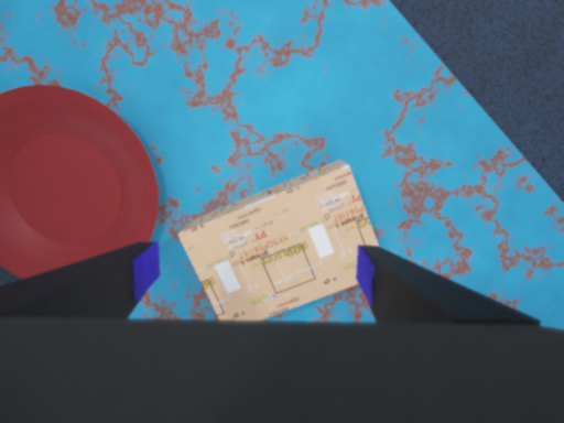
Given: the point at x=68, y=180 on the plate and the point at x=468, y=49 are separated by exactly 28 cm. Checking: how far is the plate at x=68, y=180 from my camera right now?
25.6 cm.
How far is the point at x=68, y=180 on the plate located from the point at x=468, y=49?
28 cm.
